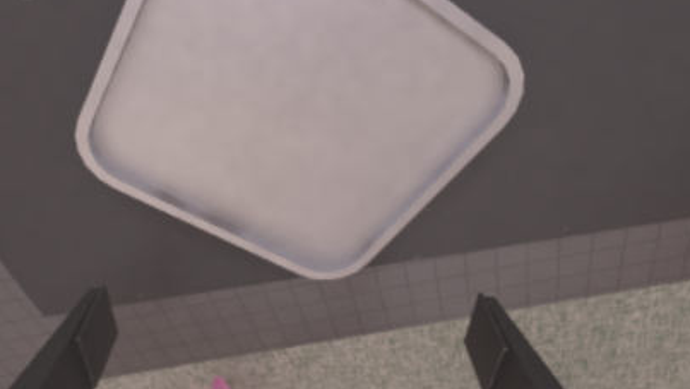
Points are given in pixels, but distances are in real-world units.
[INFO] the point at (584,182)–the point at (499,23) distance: 0.113m
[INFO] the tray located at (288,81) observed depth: 0.23m
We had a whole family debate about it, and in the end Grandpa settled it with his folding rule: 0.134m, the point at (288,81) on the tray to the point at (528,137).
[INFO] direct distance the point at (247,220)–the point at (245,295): 0.072m
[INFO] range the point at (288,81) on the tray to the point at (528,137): 0.134m
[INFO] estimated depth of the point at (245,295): 0.326m
